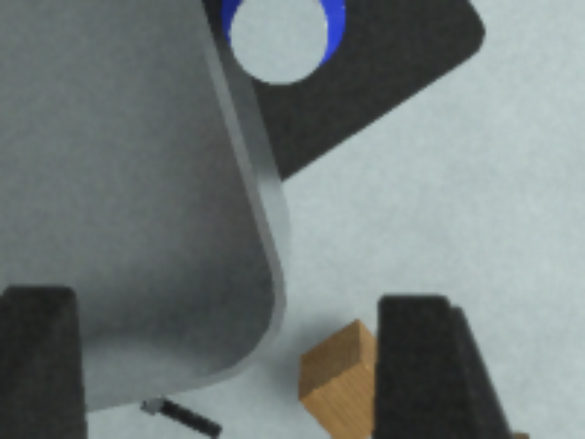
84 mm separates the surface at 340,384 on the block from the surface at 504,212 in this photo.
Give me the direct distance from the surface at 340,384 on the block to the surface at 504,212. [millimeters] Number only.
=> 84
